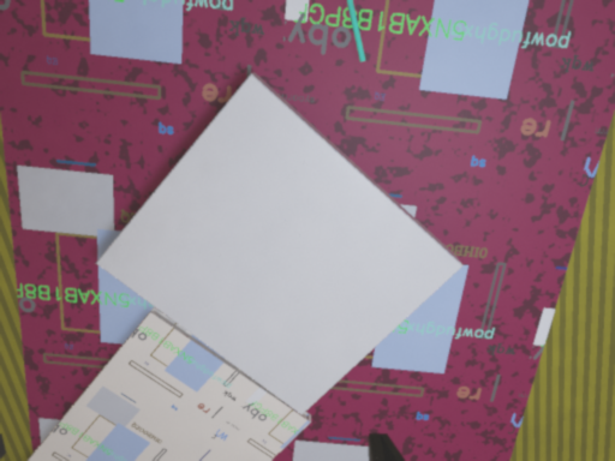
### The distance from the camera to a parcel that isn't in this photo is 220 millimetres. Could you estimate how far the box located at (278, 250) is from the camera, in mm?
348

